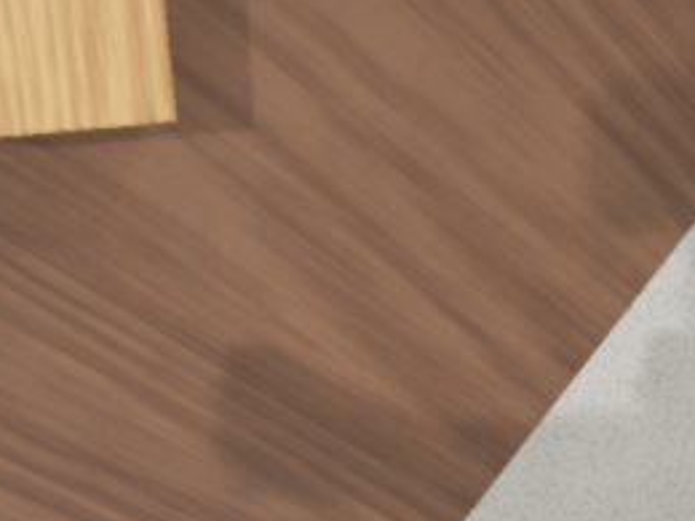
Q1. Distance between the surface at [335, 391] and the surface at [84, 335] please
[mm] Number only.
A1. 79

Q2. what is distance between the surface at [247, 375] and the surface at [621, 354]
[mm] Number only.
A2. 131

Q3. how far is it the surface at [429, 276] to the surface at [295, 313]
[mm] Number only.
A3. 43

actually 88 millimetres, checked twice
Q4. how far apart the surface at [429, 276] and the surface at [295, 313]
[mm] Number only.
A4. 88

